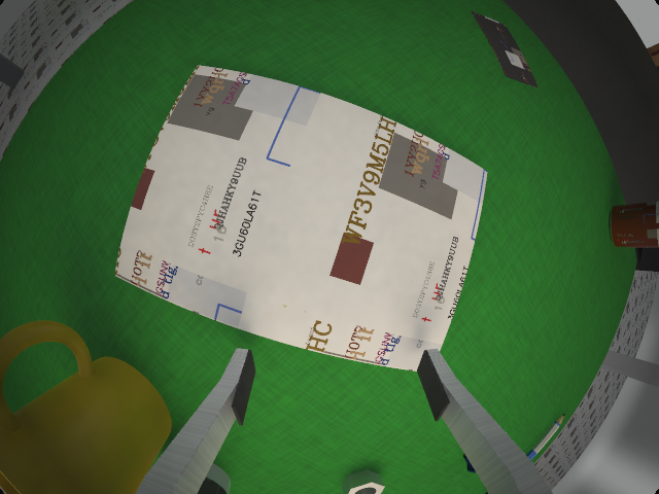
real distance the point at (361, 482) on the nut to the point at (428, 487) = 9 cm.
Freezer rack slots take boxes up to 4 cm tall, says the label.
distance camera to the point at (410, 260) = 12 cm.
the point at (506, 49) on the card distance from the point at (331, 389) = 32 cm.
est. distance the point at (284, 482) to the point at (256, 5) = 34 cm.
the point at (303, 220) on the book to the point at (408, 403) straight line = 13 cm.
